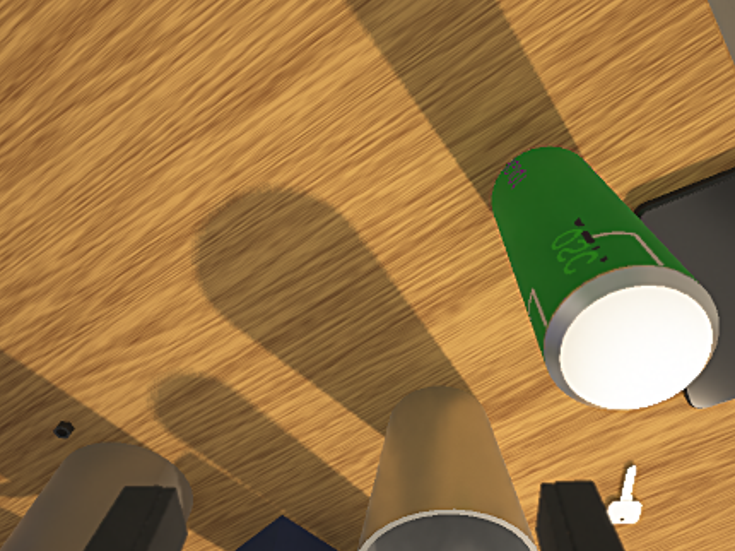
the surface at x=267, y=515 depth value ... 0.41 meters.
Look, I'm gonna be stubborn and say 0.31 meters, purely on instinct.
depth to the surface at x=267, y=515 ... 0.41 meters.
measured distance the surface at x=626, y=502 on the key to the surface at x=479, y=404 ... 0.135 meters.
